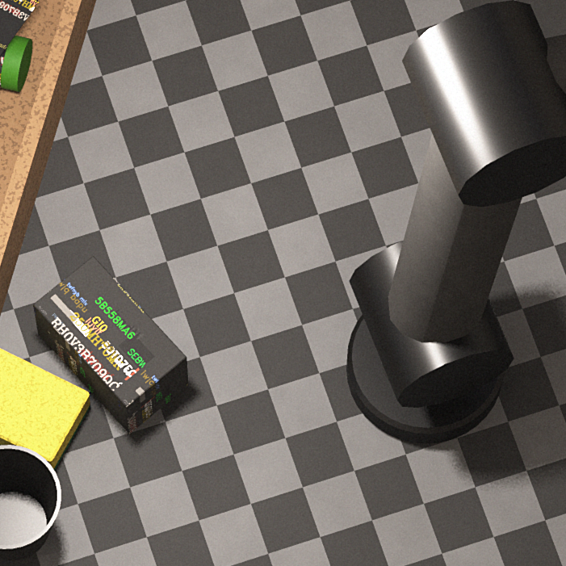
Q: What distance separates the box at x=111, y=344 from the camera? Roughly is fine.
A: approx. 10 ft
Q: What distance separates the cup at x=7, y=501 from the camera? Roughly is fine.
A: approx. 10 ft
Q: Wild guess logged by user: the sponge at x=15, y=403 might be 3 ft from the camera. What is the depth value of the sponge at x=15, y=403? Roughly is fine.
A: approx. 10 ft
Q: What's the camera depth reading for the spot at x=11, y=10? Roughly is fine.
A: approx. 10 ft
